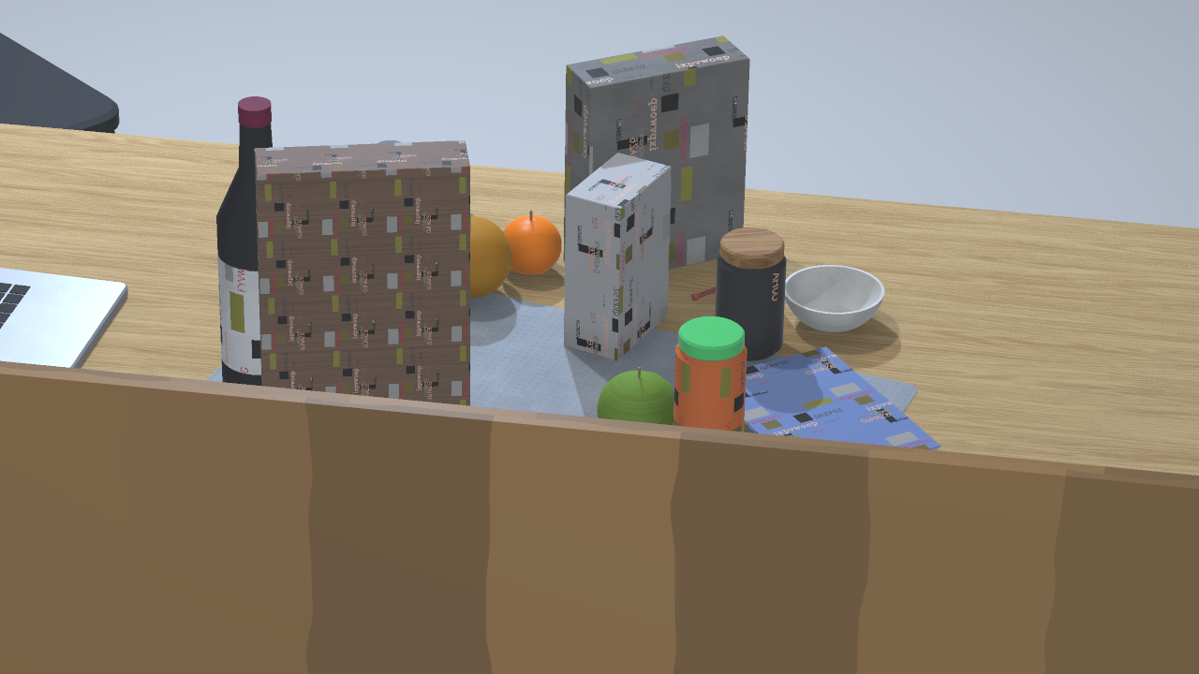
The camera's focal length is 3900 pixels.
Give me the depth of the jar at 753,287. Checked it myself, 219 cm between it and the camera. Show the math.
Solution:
Distance from the camera = 219.0 cm (your figure)
No estimate is needed, so the answer is 219.0 cm.
